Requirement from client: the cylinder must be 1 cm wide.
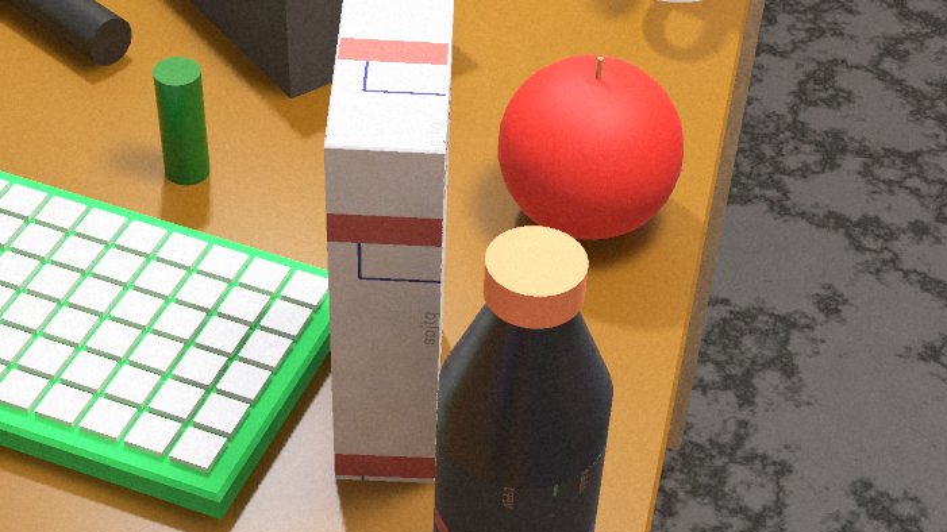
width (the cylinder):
2 cm.
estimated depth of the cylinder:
75 cm.
